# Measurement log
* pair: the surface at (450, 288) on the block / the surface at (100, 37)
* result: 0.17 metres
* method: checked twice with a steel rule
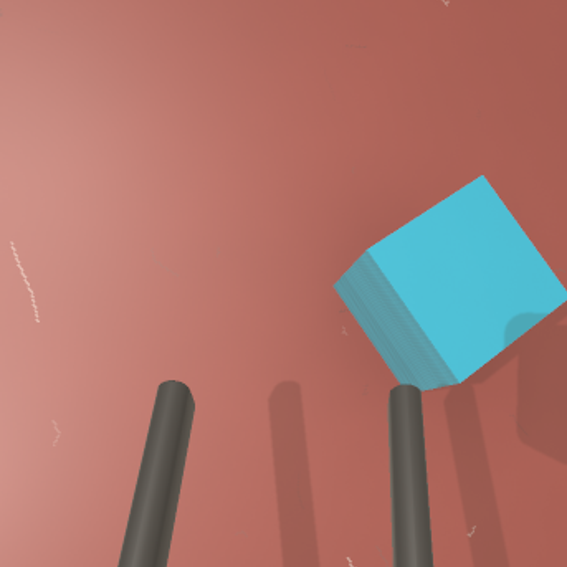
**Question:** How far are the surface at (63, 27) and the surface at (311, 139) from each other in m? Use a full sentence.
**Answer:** From the surface at (63, 27) to the surface at (311, 139) it is 0.106 m.

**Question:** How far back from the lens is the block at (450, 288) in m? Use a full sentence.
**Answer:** The range from the camera to the block at (450, 288) is 0.2 m.

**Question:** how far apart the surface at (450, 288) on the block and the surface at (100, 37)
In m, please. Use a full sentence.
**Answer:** Taking depth into account, the surface at (450, 288) on the block and the surface at (100, 37) are 0.17 m apart.

